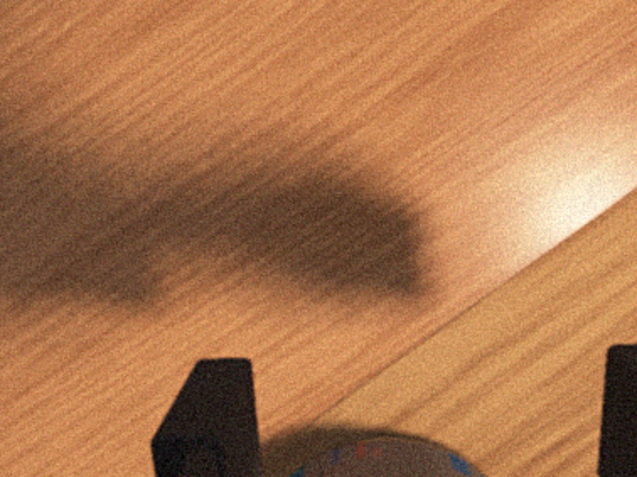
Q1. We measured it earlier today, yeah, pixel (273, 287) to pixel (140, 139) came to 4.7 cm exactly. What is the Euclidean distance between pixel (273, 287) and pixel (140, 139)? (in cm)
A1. 4.7 cm

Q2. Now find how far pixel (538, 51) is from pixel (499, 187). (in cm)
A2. about 3.2 cm

